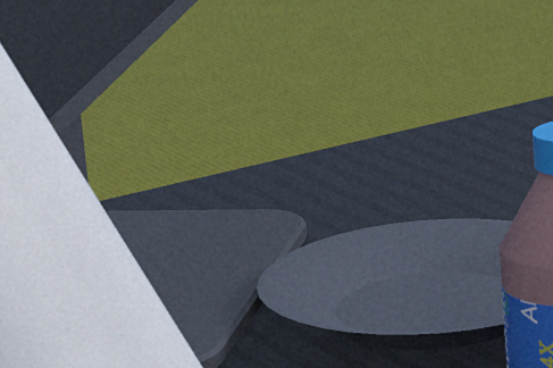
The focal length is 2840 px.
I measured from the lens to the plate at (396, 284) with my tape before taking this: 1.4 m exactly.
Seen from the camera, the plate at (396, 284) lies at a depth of 1.4 m.
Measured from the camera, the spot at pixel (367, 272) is 1.41 m away.
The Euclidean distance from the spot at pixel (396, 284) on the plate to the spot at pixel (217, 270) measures 0.09 m.
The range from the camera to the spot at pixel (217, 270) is 1.42 m.
